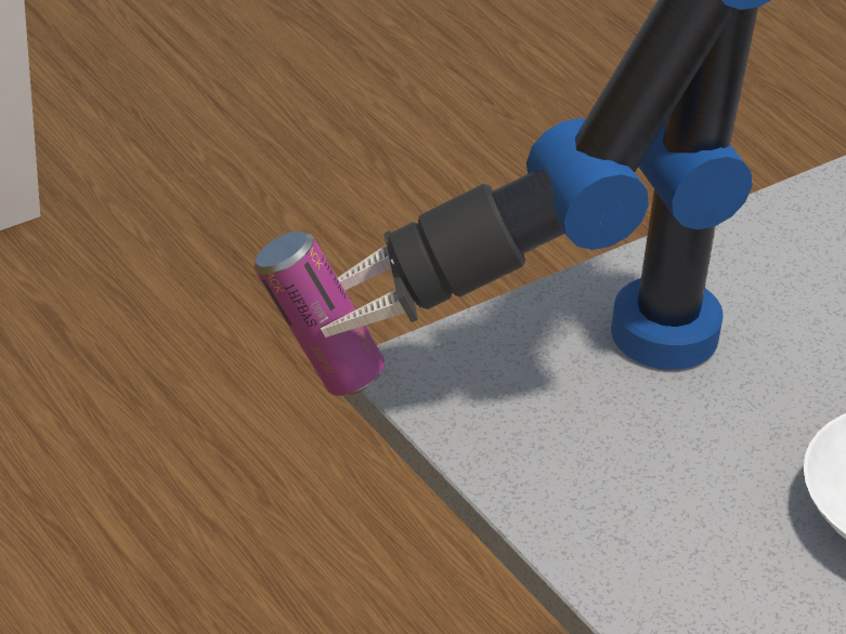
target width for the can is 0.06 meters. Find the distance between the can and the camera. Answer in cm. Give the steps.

Real size ≈ 5.2 cm
Opposite edges: (291, 331), (348, 297)
Size in the image = √((348 − 291)² + (331 − 297)²) = 66 px
Focal length ≈ 2320 px
Depth = focal length × real size / size in the image = 2320 × 5.2 / 66 = 182.8 cm
